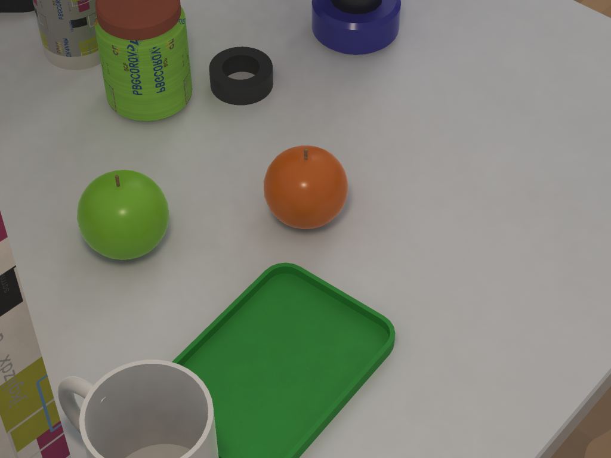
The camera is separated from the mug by 743 mm.
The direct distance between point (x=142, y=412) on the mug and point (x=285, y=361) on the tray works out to 119 mm.
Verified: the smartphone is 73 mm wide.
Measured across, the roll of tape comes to 53 mm.
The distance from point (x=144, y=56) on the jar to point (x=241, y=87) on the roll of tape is 96 mm.
